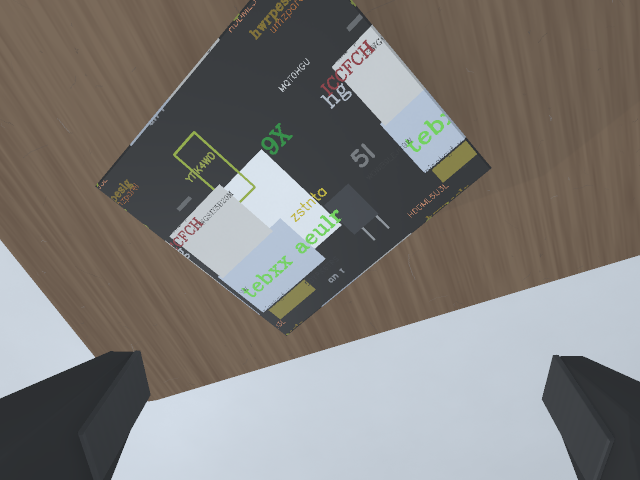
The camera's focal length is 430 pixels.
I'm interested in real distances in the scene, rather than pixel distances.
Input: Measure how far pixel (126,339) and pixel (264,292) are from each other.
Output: Around 142 mm
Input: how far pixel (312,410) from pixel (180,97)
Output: Around 227 mm
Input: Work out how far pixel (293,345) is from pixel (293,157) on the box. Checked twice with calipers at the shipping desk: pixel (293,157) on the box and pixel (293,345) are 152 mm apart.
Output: 152 mm
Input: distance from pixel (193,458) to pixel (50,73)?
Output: Around 265 mm
